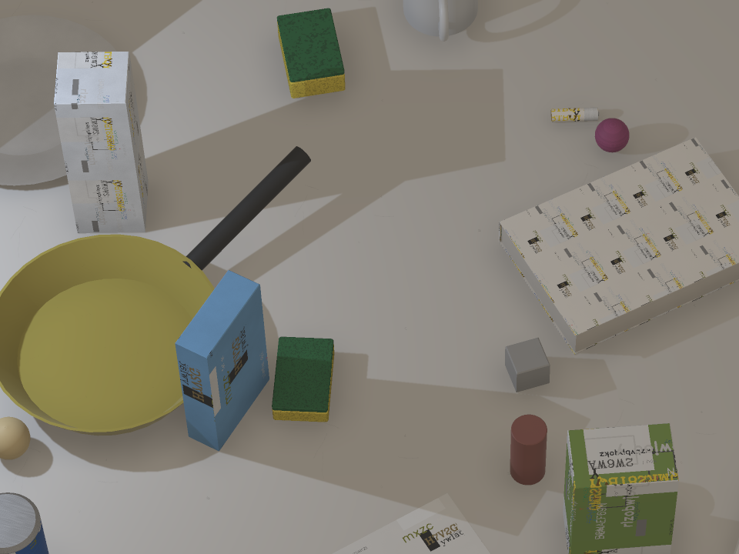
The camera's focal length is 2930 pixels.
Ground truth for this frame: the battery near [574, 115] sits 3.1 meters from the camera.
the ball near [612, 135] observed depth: 3.06 meters
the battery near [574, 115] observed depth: 3.1 meters
